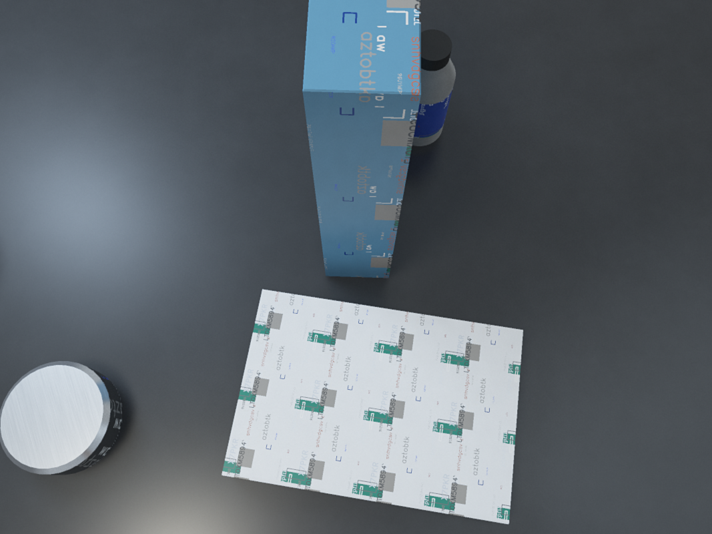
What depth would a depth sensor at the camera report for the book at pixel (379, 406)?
Approximately 476 millimetres
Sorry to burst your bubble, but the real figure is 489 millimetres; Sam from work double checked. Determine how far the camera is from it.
489 millimetres
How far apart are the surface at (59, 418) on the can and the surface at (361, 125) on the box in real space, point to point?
Approximately 342 millimetres
